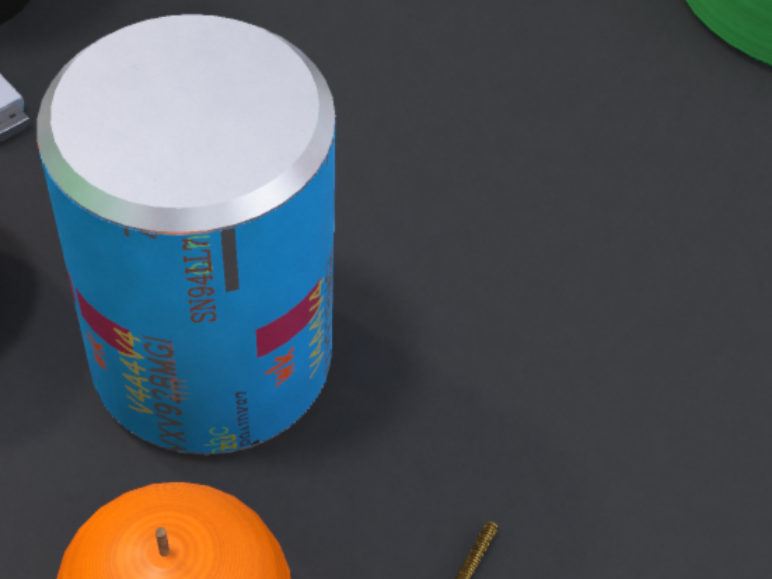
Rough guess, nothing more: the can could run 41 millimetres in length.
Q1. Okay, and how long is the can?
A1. ~125 millimetres.

